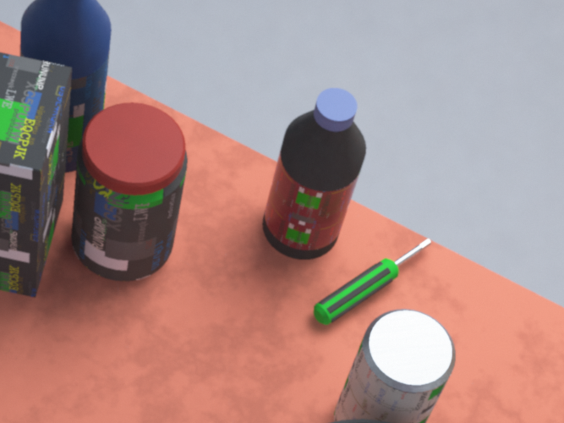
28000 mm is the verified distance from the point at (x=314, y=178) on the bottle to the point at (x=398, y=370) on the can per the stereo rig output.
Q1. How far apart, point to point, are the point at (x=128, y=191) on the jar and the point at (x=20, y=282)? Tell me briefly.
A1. 131 mm or so.

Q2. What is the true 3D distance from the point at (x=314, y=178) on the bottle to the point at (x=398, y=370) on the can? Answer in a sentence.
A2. I think there's been a mix-up: it looks like 171 mm, not 28000 mm.

